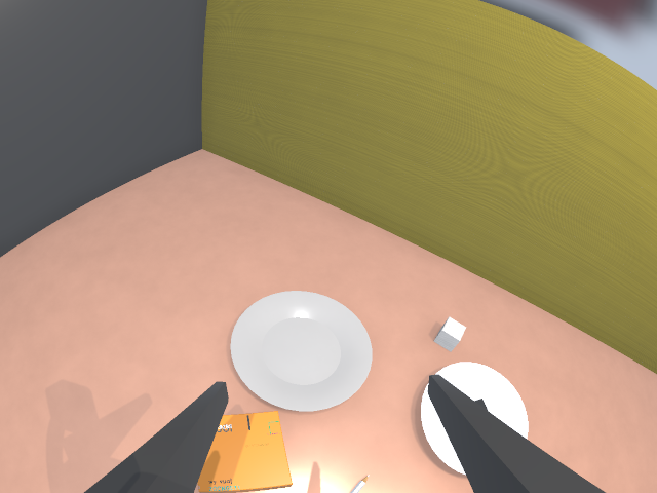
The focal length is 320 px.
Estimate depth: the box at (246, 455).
27.5 cm

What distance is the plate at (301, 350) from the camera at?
41.8 cm

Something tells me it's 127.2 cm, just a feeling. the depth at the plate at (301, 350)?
41.8 cm

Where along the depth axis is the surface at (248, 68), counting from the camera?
63.2 cm

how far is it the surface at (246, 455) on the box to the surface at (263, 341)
16.8 cm

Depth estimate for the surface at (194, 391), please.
34.4 cm

